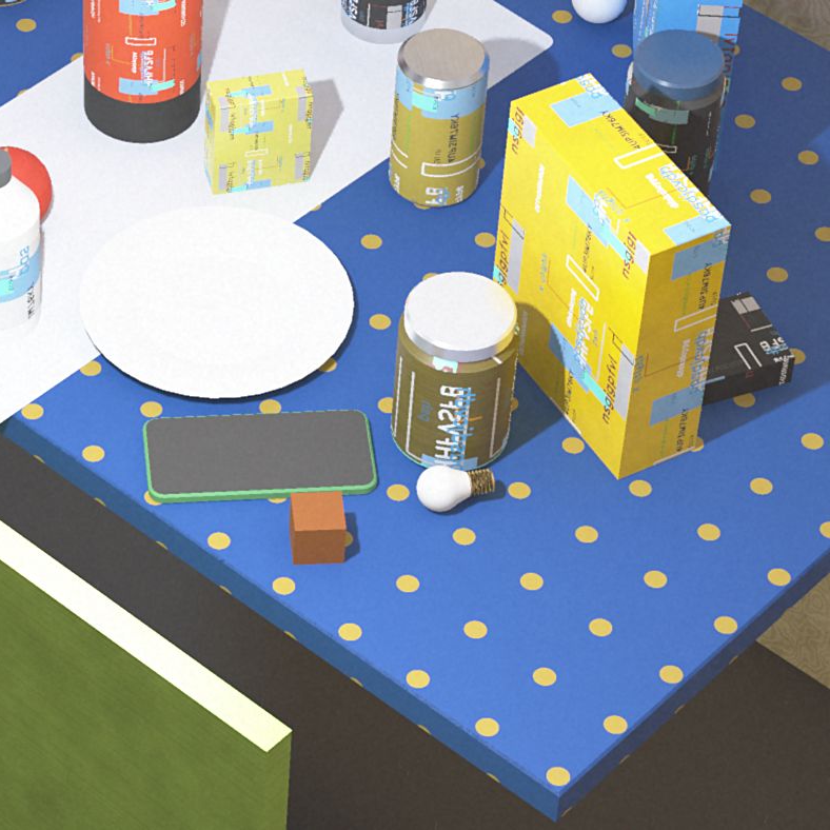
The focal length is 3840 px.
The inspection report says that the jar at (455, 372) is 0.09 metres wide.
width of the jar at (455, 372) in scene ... 0.09 metres
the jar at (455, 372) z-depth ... 2.89 metres
